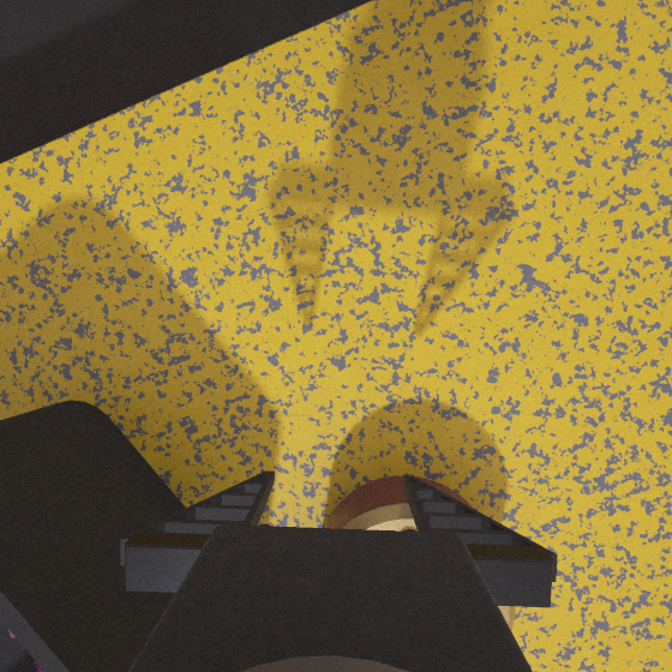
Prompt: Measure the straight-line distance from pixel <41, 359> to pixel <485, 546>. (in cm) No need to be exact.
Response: 22

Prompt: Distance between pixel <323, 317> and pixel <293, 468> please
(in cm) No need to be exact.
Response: 8

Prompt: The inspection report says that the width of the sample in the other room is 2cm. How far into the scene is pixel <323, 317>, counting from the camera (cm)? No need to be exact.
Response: 18

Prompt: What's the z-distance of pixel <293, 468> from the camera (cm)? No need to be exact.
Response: 19

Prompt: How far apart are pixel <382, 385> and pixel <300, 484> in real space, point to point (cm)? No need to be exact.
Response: 7

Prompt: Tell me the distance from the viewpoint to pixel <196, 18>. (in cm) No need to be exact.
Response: 46

